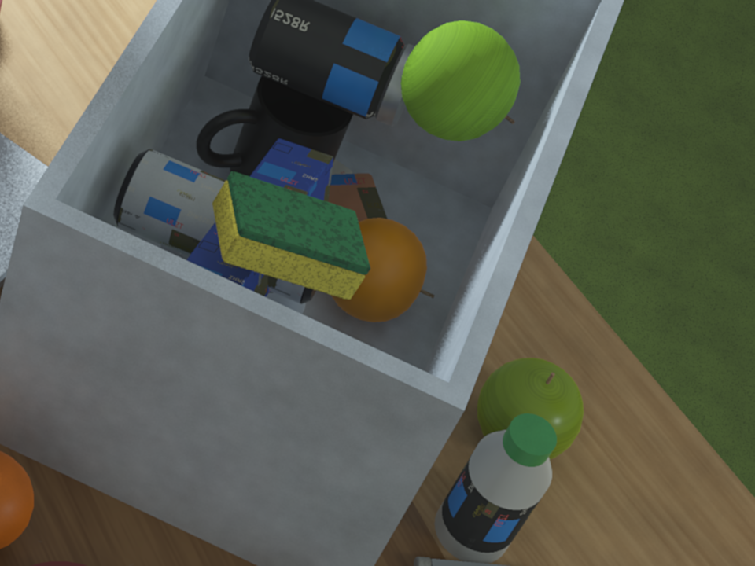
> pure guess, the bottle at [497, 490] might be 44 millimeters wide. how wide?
Approximately 49 millimeters.
